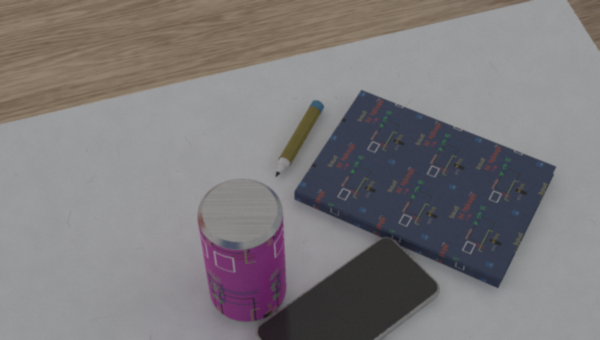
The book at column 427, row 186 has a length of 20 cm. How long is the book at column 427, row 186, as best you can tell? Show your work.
Real span = 20.0 cm, as given
There's nothing to calculate: the length is 20.0 cm.
